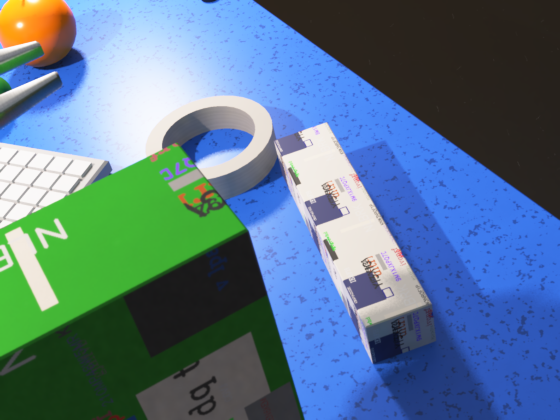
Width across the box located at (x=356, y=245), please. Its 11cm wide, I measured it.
11cm.

